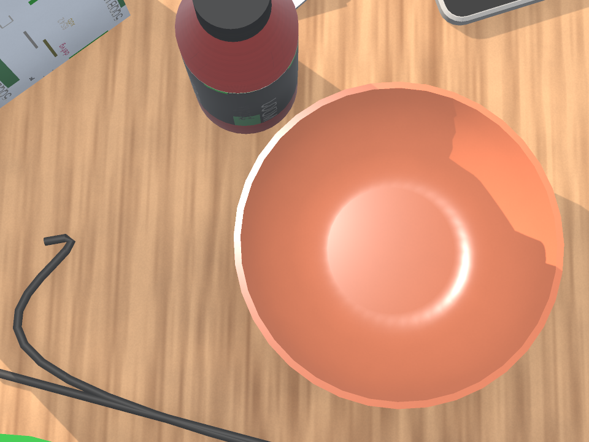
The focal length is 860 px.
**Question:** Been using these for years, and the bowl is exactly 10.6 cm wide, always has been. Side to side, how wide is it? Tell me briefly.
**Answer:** The physical width of the bowl comes out to 10.6 cm.

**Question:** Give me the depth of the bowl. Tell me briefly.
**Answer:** The distance between the lens and the bowl is 30.1 cm.

